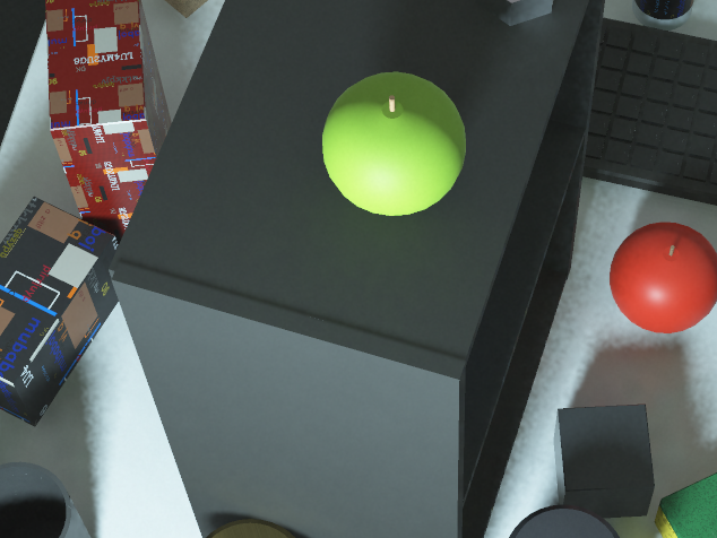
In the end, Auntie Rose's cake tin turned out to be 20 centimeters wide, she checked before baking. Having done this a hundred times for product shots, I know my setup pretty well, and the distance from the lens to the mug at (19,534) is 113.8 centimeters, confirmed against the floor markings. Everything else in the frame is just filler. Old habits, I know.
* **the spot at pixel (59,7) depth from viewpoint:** 111.2 centimeters
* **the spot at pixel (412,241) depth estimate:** 81.6 centimeters
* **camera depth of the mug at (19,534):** 113.8 centimeters
